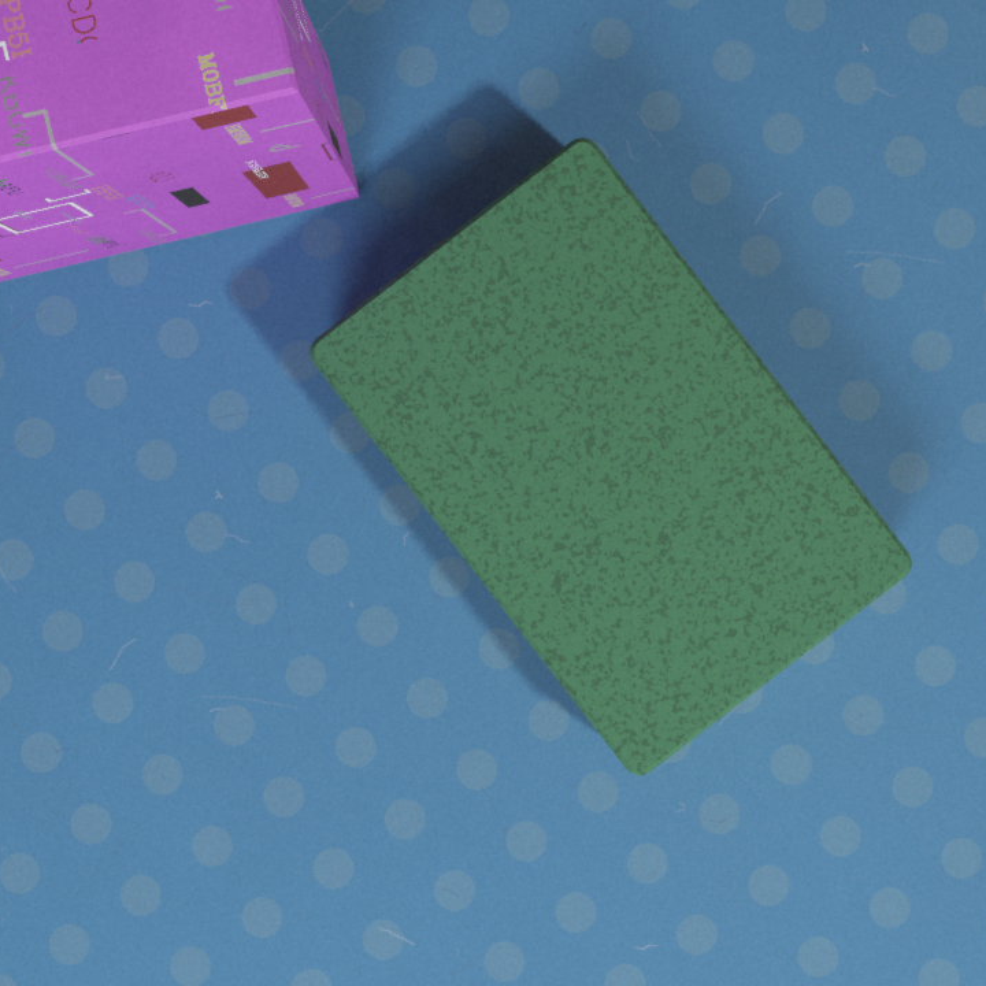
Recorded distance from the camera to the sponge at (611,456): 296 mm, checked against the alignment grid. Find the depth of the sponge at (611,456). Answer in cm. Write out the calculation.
Distance = 29.6 cm (from the question)
So the depth is 29.6 cm.
